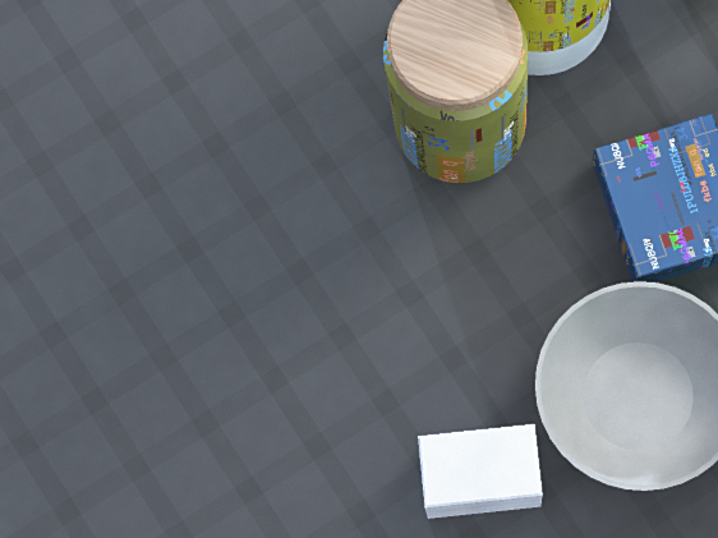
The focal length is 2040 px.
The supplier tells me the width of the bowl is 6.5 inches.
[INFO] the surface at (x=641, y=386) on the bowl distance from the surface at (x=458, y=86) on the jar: 11.8 inches
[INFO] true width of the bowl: 6.5 inches
